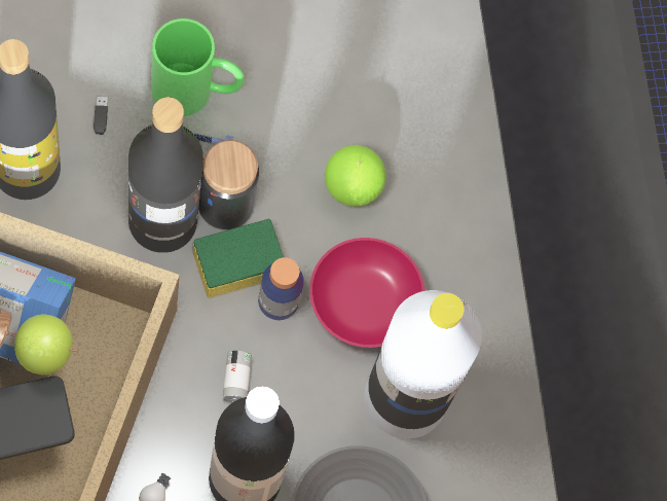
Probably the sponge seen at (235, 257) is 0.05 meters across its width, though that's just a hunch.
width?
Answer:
0.06 meters
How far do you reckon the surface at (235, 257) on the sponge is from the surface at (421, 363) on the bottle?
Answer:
Roughly 0.32 meters.
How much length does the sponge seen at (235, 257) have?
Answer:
0.09 meters, roughly.
